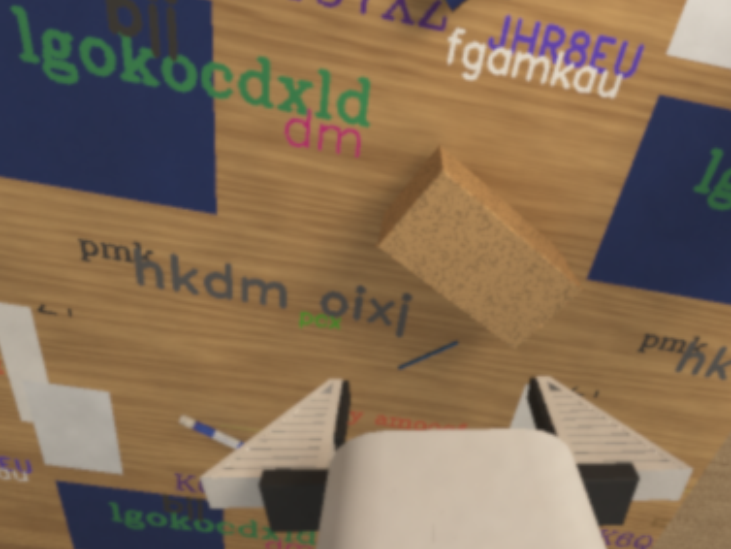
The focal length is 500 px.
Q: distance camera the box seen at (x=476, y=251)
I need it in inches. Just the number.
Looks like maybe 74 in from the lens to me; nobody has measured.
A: 10.1
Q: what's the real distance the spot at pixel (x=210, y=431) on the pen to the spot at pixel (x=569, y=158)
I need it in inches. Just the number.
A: 12.9
